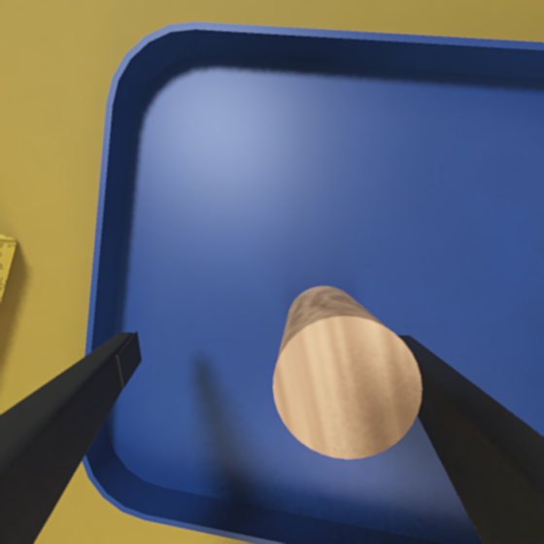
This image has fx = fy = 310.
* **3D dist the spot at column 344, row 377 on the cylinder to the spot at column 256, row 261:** 8.7 centimeters
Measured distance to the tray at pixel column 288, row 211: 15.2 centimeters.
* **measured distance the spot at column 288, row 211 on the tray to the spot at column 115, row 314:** 10.5 centimeters
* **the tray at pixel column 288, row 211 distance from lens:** 15.2 centimeters
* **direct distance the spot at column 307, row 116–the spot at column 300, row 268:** 7.4 centimeters
